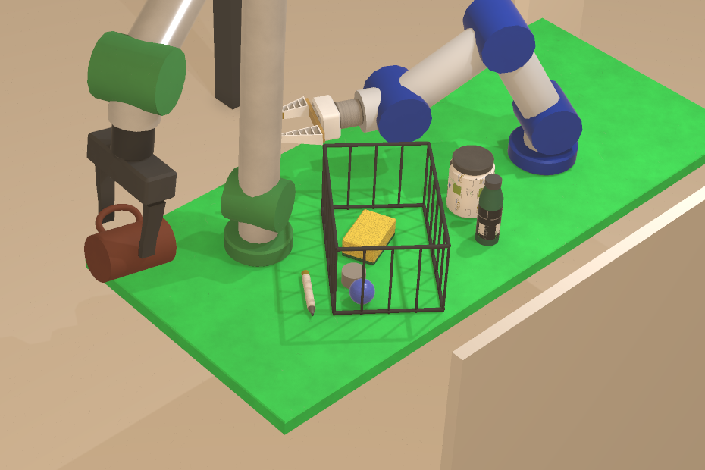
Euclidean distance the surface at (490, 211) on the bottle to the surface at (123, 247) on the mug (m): 0.82
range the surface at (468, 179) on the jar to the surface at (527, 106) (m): 0.2
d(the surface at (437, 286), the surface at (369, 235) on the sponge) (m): 0.15
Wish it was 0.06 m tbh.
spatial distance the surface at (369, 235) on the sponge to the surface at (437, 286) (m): 0.15
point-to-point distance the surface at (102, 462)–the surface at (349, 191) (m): 1.12
